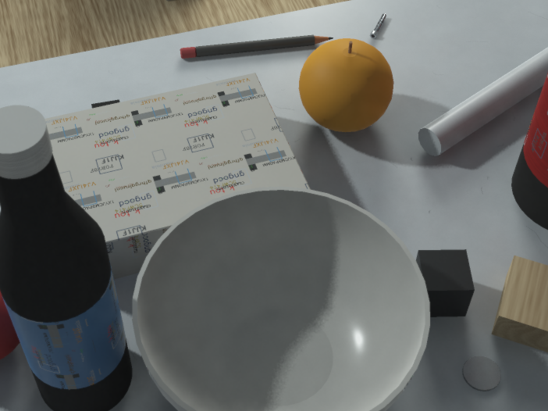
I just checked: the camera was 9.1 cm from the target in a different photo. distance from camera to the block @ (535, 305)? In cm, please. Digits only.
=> 59.4
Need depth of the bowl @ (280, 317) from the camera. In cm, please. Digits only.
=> 60.8
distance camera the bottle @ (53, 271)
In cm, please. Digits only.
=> 44.9
